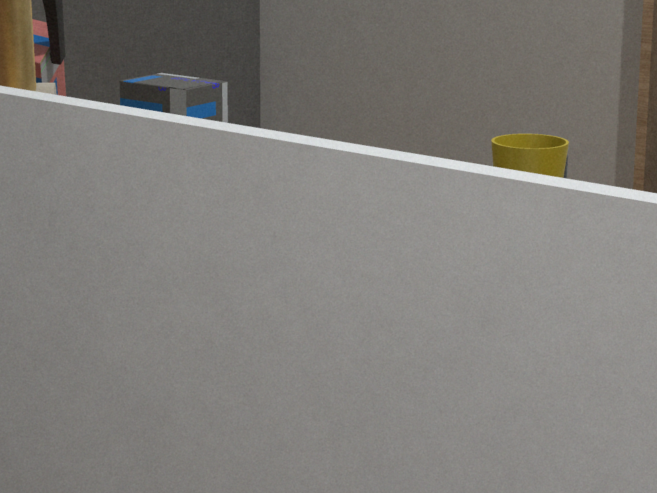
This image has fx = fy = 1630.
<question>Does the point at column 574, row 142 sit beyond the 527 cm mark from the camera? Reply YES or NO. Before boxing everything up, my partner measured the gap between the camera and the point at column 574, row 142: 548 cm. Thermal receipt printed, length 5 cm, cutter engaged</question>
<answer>YES</answer>
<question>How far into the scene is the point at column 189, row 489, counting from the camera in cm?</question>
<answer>123 cm</answer>
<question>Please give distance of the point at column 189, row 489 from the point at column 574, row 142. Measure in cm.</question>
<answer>438 cm</answer>
